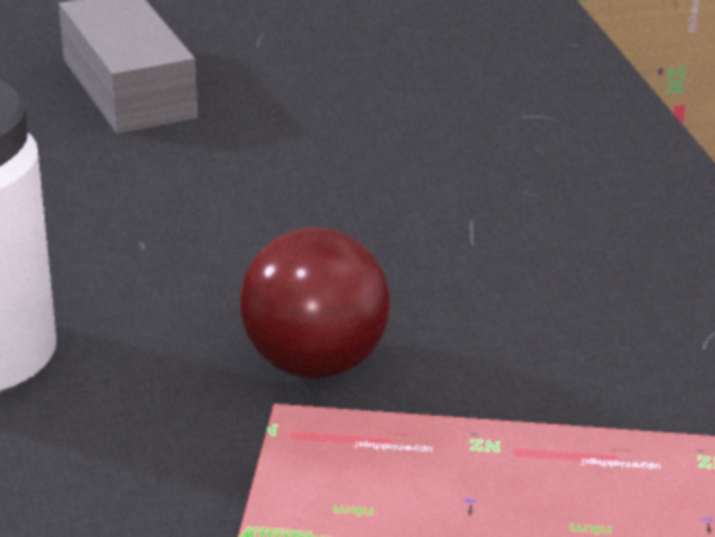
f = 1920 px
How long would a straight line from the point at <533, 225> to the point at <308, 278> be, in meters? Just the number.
0.164
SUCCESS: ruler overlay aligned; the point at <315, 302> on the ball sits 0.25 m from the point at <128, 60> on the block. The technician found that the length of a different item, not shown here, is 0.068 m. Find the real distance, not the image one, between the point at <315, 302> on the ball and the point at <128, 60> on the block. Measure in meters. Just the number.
0.25
